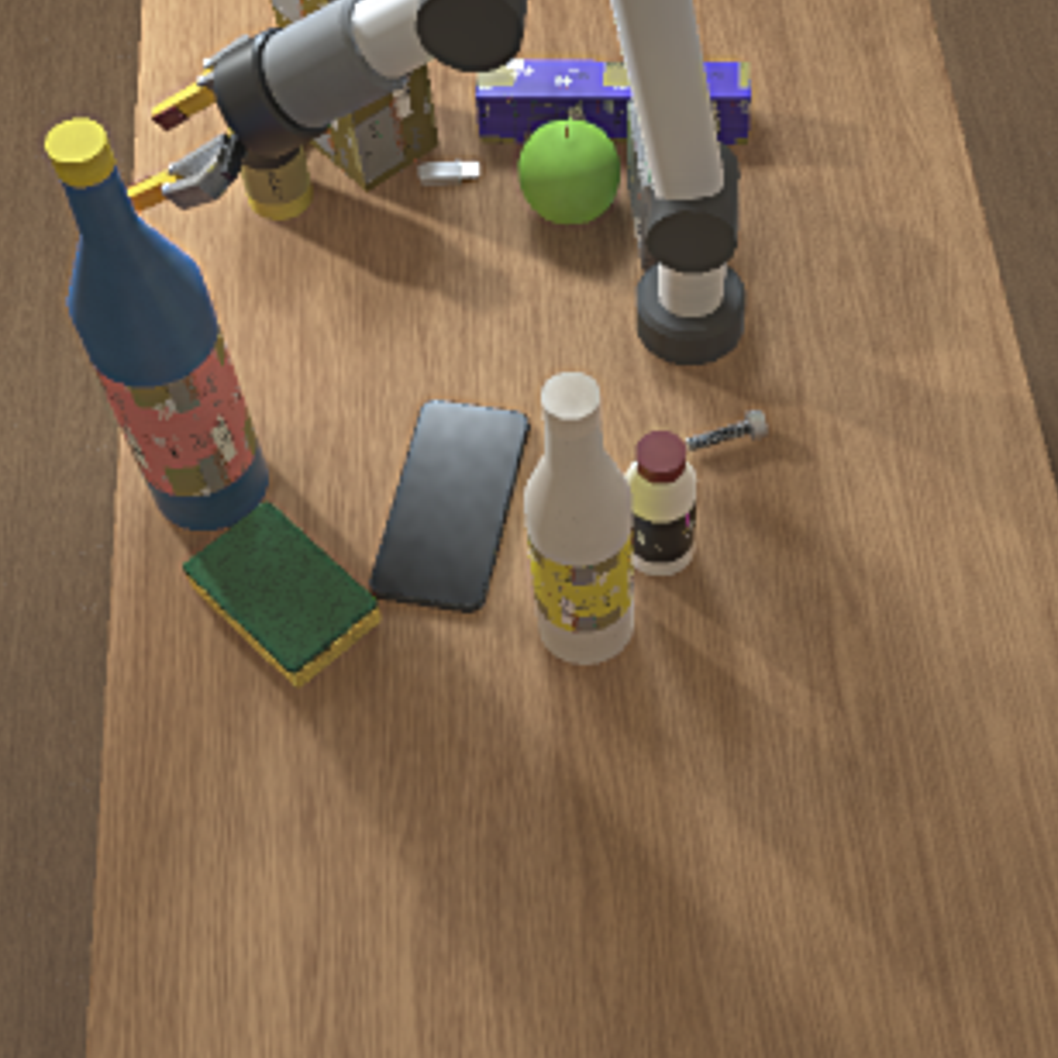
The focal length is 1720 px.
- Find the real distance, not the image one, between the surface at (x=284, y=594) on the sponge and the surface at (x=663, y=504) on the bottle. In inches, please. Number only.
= 9.5
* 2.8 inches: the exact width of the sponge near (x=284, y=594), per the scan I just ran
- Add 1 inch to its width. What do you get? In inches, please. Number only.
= 3.8
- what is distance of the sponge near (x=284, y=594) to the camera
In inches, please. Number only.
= 40.5
